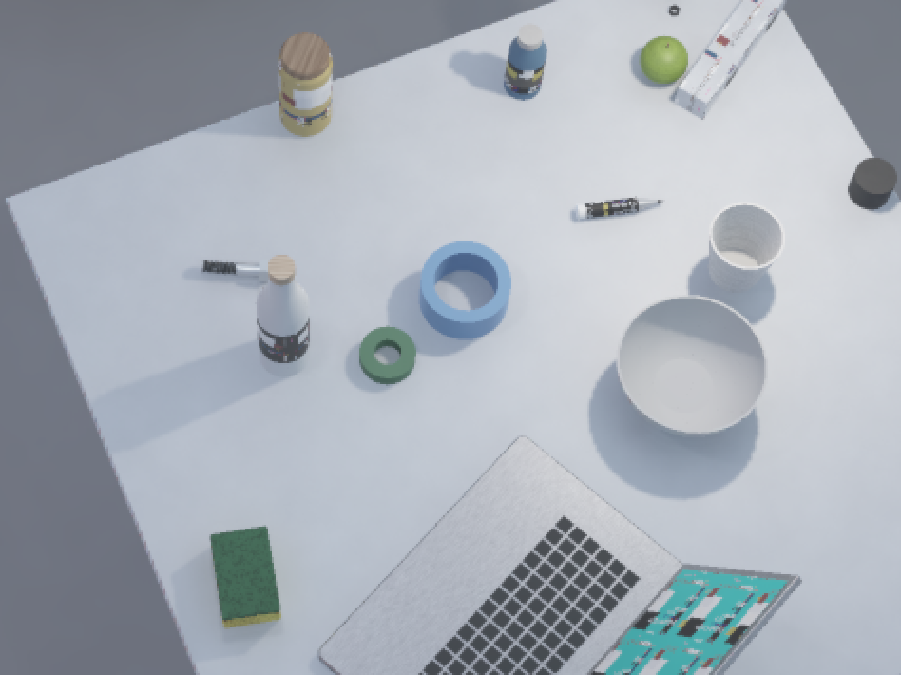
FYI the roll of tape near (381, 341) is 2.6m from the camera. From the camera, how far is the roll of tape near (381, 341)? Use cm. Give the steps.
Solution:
Depth ≈ 260.0 cm (as stated)
No estimate is needed, so the answer is 260.0 cm.
